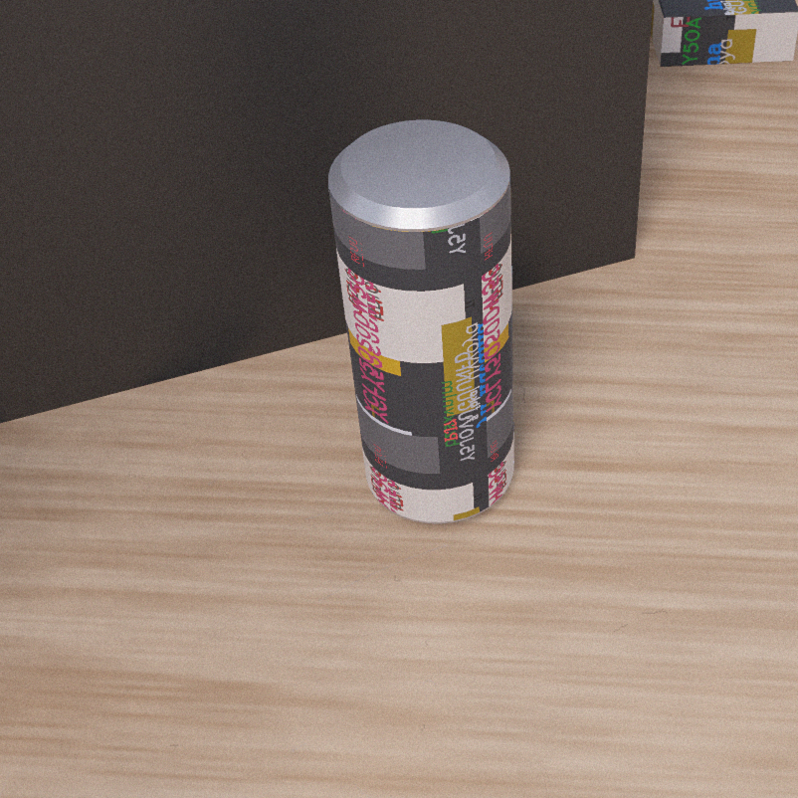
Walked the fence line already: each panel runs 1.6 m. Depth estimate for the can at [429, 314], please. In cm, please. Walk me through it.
Real size ≈ 5.1 cm
Opposite edges: (346, 323), (511, 319)
Size in the image = √((511 - 346)² + (323 - 319)²) = 165 px
Focal length ≈ 1320 px
Depth = focal length × real size / size in the image = 1320 × 5.1 / 165 = 40.8 cm
